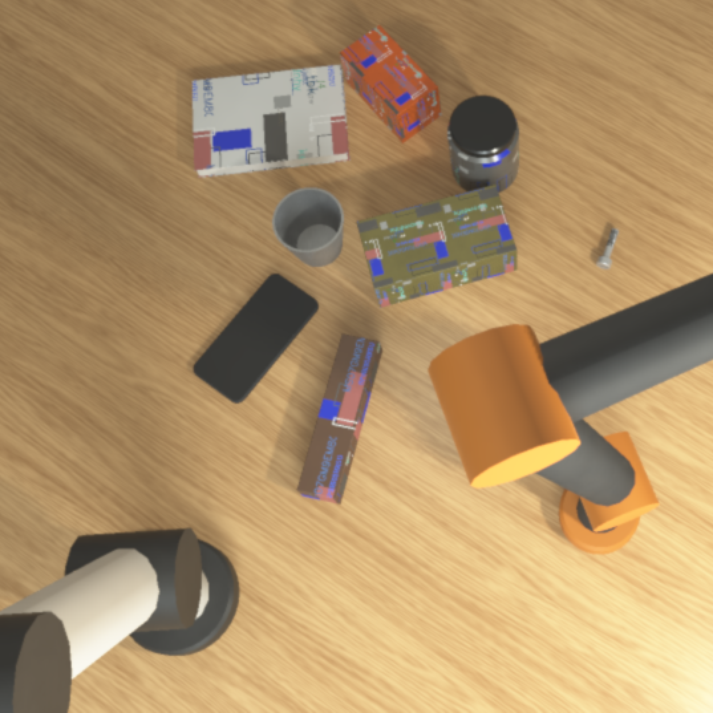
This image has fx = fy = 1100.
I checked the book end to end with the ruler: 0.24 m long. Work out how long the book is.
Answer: 0.24 m
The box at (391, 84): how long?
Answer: 0.17 m
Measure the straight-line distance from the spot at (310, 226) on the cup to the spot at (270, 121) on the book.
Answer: 0.19 m
